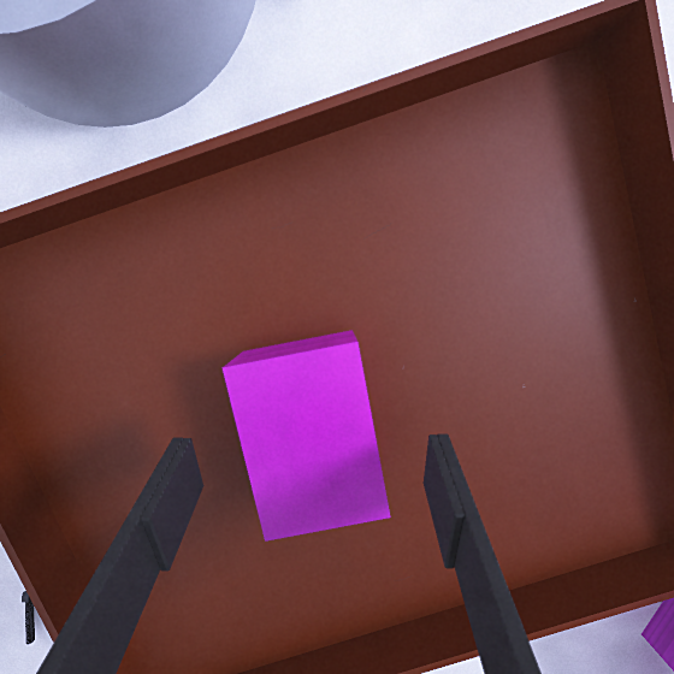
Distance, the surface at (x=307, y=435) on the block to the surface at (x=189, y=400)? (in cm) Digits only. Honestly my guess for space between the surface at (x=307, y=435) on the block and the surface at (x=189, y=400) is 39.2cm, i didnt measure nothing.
5.4
